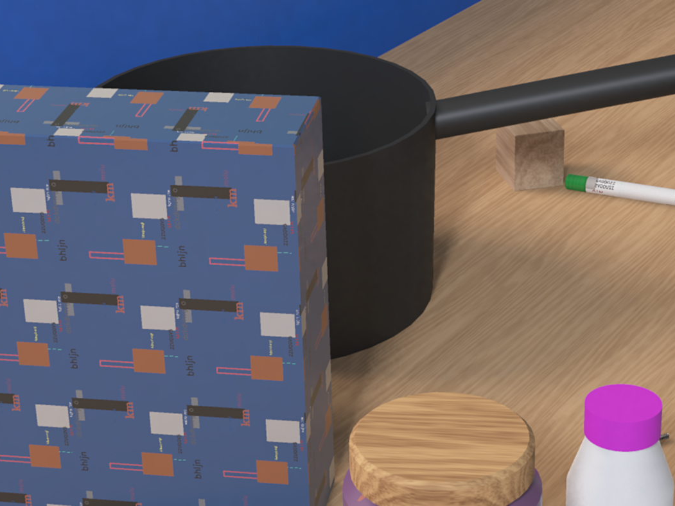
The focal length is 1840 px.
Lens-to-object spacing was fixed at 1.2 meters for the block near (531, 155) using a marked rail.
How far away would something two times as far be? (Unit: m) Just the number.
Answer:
2.4
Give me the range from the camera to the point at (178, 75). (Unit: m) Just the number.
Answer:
1.12
